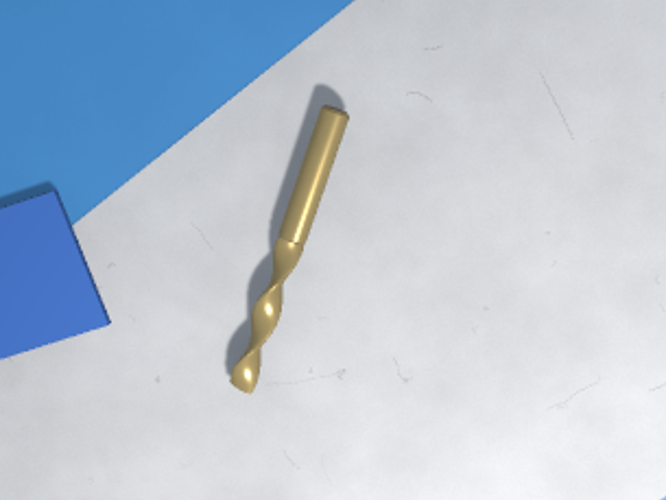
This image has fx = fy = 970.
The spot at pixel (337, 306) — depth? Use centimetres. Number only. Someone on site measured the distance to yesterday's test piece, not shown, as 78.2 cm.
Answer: 40.5
